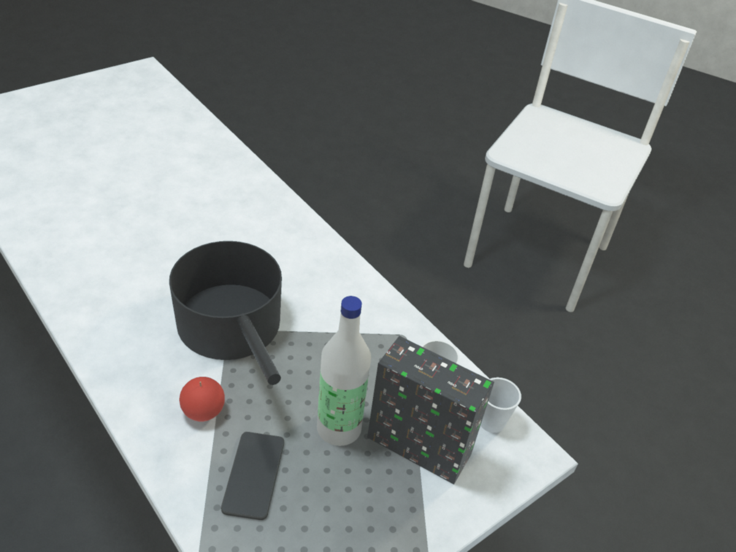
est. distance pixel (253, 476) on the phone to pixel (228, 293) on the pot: 41.6 centimetres.
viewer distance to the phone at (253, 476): 119.5 centimetres.
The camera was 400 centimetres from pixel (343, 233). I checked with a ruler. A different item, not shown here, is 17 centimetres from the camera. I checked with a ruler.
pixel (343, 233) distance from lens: 400 centimetres.
